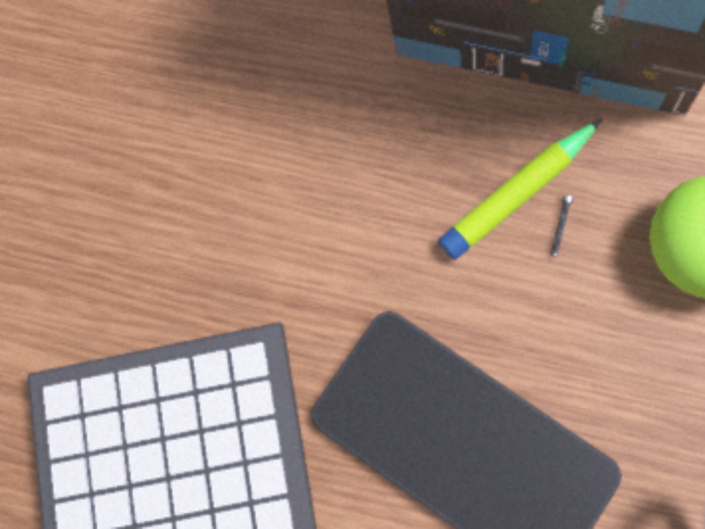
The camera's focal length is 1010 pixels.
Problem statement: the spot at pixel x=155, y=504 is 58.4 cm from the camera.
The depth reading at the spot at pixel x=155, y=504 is 58.4 cm.
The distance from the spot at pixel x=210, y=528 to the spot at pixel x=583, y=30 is 34.3 cm.
